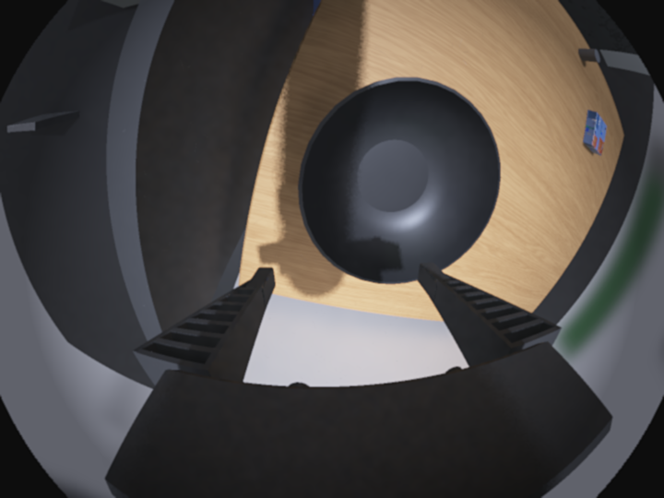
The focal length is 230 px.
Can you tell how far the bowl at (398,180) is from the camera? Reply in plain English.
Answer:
In camera coordinates, the bowl at (398,180) has a depth of 22.1 centimetres.
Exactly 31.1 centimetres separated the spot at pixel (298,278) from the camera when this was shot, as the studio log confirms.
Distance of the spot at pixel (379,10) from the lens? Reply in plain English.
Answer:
The distance from the camera to the spot at pixel (379,10) is 13.4 centimetres.
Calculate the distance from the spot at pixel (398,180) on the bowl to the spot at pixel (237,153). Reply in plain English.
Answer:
The direct distance between the spot at pixel (398,180) on the bowl and the spot at pixel (237,153) works out to 18.8 centimetres.
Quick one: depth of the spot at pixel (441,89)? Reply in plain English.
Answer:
The spot at pixel (441,89) is at a depth of 13.9 centimetres.
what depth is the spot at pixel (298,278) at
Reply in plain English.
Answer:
The range from the camera to the spot at pixel (298,278) is 31.1 centimetres.
